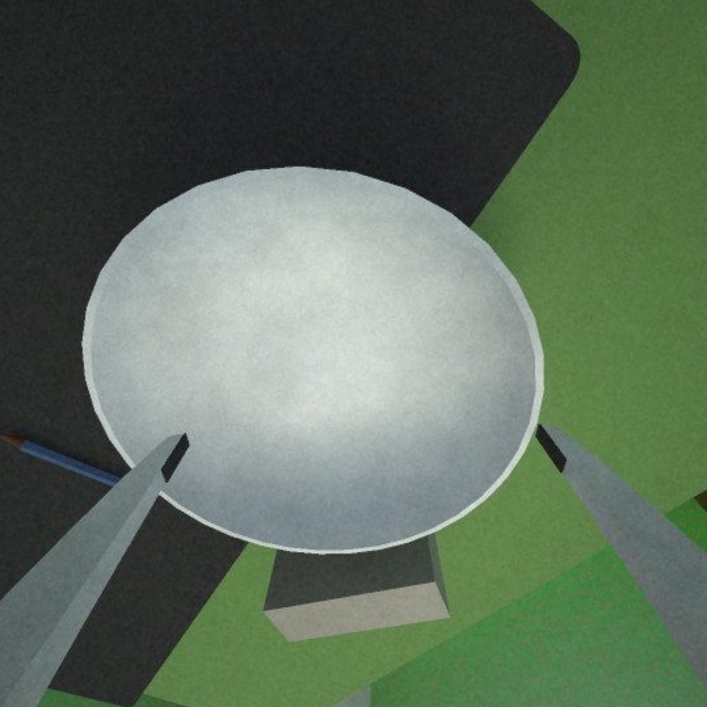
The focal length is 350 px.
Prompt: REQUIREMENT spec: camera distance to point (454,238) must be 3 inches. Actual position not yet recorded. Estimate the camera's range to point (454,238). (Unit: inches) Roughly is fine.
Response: 5

